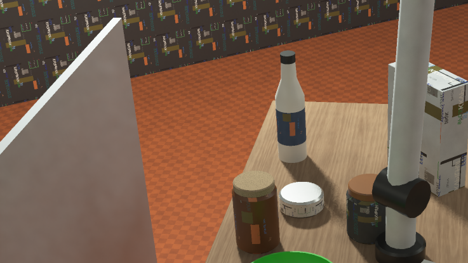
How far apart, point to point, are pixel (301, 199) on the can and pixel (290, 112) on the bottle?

approx. 0.22 m

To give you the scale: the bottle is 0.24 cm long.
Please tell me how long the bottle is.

That 0.24 cm doesn't fit this picture. I'd estimate 0.24 m.

